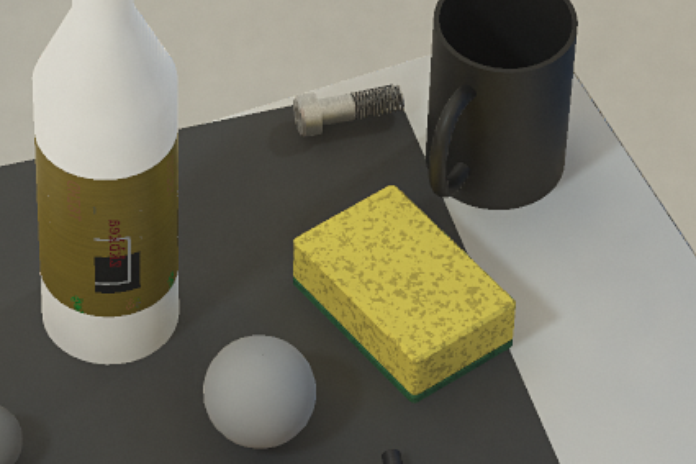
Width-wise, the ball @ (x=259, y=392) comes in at 0.06 m.
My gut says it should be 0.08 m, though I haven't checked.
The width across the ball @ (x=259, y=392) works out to 0.06 m.
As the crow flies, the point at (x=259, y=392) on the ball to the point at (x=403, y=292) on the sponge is 0.12 m.
